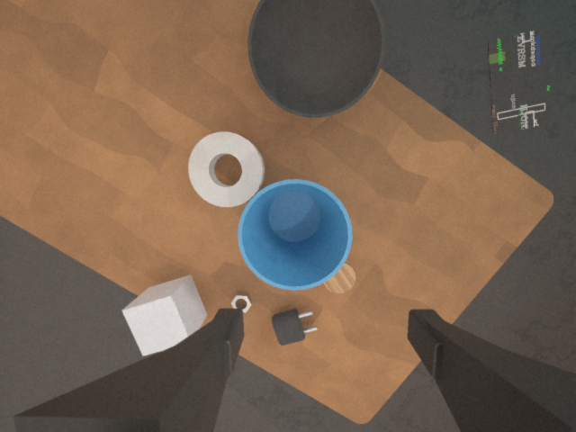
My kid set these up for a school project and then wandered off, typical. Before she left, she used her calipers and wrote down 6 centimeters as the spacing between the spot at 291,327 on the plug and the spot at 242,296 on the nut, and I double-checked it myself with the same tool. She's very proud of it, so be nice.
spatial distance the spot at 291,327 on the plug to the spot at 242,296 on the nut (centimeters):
6
